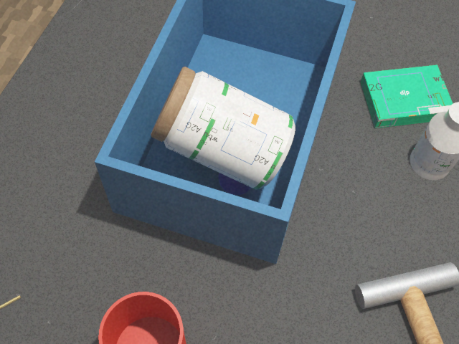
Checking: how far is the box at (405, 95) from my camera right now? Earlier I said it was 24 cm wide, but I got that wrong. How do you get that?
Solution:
Actual size ≈ 10.5 cm
Edges: (366, 100), (448, 91)
Size in pixels = sqrt((448 - 366)^2 + (100 - 91)^2) = 82 px
Focal length ≈ 580 px
Distance from the camera = focal length * actual size / size in pixels = 580 * 10.5 / 82 = 74.3 cm
